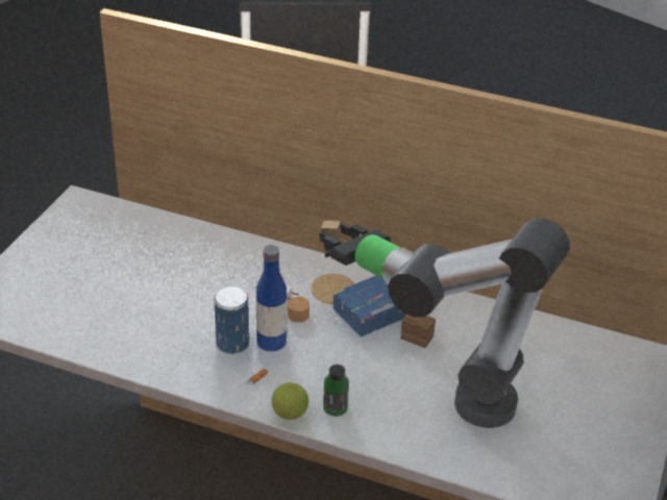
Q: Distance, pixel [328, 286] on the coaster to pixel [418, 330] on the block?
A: Approximately 0.8 ft.
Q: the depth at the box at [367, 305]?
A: Roughly 7.6 ft.
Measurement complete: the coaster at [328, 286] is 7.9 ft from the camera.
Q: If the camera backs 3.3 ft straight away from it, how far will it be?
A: That would be 11.2 ft.
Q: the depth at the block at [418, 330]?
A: That's 7.4 ft.
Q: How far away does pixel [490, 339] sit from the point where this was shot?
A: The depth is 6.6 ft.
